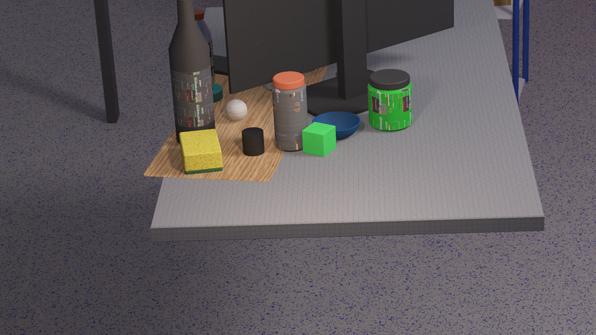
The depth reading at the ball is 10.1 ft.
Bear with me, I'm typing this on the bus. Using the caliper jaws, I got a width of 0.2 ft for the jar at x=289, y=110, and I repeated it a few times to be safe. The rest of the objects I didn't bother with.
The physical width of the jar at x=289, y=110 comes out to 0.2 ft.
